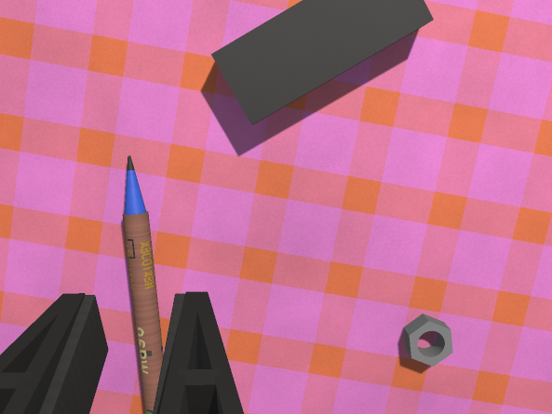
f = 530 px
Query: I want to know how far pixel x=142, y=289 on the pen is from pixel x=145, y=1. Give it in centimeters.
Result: 10.5 cm
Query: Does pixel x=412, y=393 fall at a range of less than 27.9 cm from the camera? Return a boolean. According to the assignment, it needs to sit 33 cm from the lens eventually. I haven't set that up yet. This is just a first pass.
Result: true
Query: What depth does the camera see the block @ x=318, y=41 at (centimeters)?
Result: 17.8 cm
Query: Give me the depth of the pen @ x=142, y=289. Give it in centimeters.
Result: 19.7 cm
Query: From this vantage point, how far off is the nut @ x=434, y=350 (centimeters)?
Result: 20.9 cm
